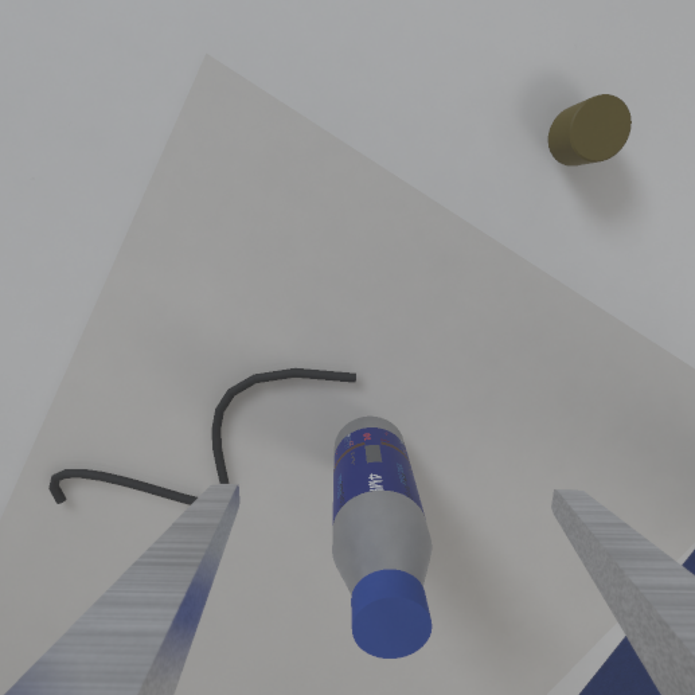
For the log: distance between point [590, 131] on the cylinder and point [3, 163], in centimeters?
30.2cm.
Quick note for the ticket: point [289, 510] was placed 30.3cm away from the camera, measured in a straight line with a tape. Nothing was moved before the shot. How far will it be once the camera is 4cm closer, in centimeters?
26.3cm.
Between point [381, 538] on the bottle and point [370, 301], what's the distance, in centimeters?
13cm.
